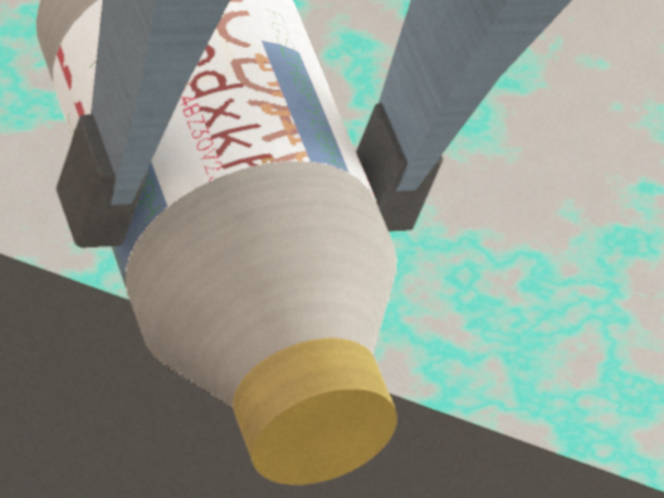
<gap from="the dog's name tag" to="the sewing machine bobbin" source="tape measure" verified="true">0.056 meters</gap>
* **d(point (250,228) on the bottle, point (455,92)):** 0.049 meters.
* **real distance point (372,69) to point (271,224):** 1.5 meters.
